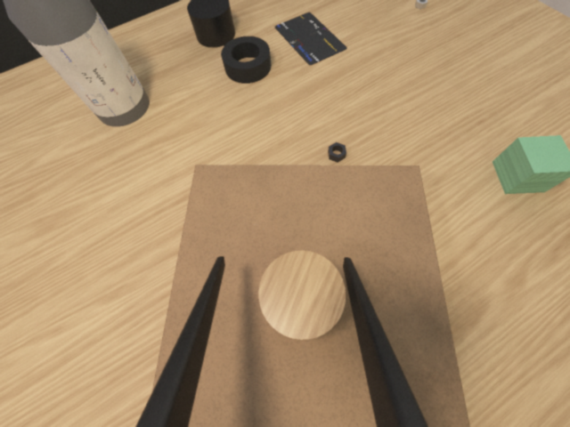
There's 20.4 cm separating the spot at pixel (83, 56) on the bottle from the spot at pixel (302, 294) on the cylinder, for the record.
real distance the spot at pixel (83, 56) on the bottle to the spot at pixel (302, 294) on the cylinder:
20.4 cm
